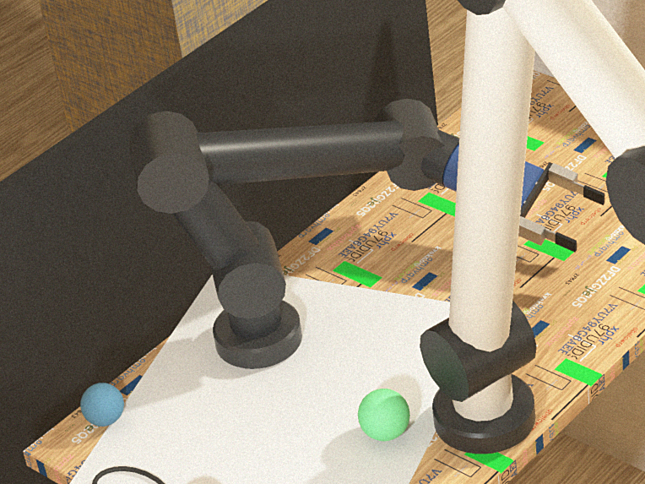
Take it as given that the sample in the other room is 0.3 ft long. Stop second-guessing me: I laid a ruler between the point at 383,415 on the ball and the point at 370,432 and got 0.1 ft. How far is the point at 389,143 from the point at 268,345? 1 ft
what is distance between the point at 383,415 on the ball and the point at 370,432 I get 0.1 ft.
